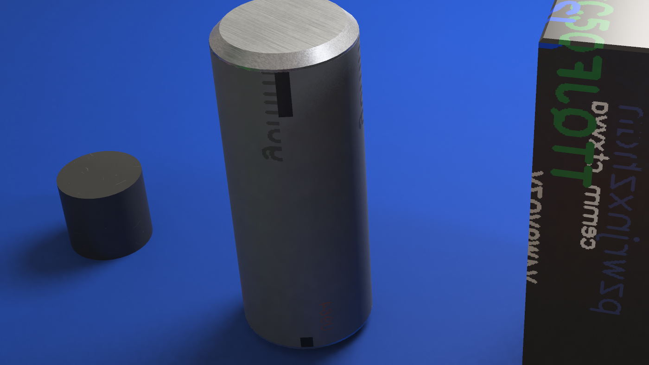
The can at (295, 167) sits 40.4 cm from the camera.
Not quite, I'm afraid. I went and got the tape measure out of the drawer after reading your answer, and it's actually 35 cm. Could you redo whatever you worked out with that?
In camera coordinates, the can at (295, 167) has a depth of 35 cm.
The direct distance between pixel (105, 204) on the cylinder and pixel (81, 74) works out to 15.8 cm.
